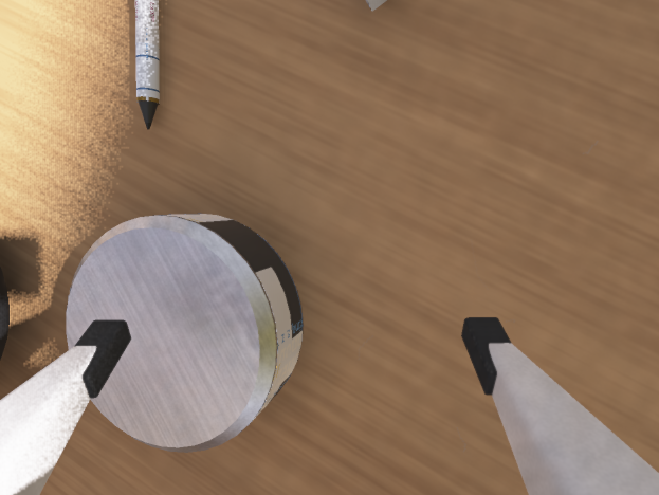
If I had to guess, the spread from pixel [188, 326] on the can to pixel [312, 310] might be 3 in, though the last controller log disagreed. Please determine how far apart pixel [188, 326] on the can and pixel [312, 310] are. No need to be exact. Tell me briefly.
~2 in
